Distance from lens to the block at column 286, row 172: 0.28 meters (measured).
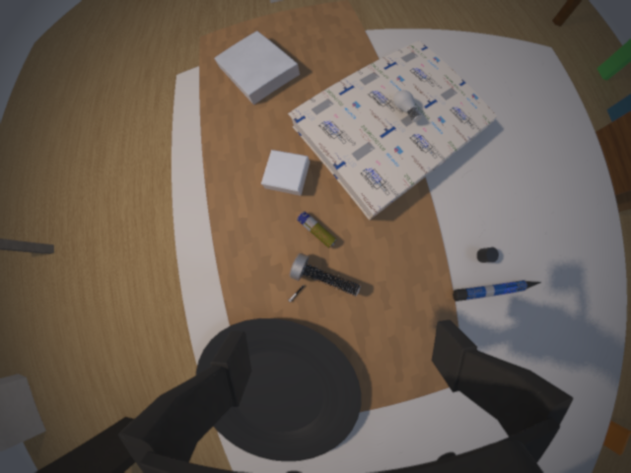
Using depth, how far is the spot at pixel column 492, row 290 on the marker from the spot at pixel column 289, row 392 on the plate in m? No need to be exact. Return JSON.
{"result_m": 0.26}

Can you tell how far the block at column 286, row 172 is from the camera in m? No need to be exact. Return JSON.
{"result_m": 0.28}

